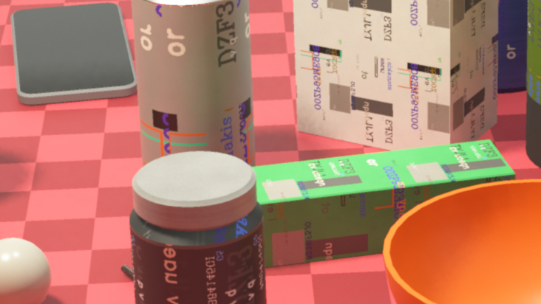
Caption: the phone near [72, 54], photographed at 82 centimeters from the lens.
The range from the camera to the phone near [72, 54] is 82 centimeters.
